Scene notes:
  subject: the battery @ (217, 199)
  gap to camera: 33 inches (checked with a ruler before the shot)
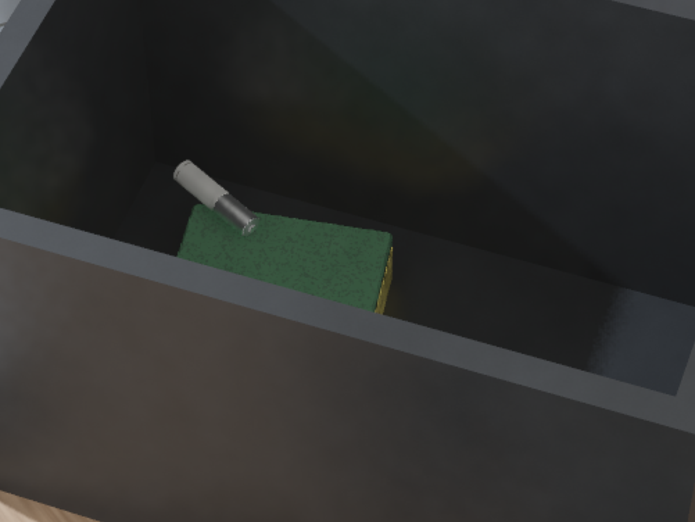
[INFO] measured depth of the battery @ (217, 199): 33 inches.
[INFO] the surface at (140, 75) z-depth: 33.6 inches.
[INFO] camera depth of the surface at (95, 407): 29.3 inches.
